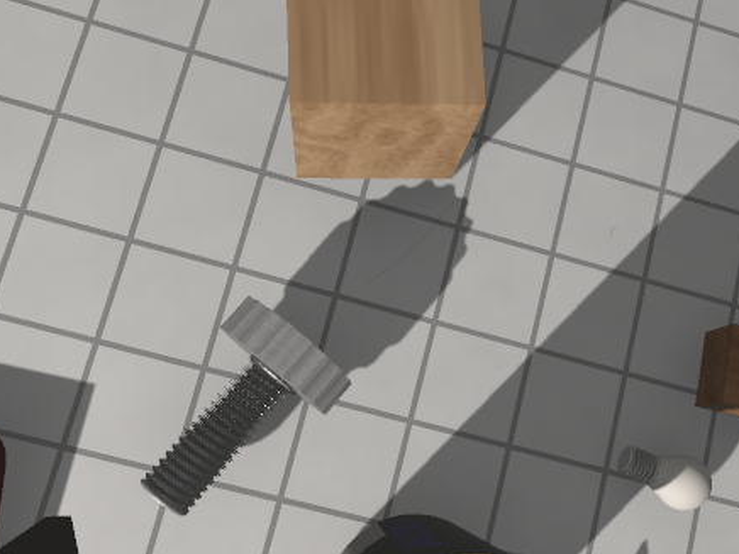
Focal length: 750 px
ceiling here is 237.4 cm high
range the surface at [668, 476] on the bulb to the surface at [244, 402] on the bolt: 16 cm
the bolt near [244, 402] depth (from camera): 25.7 cm
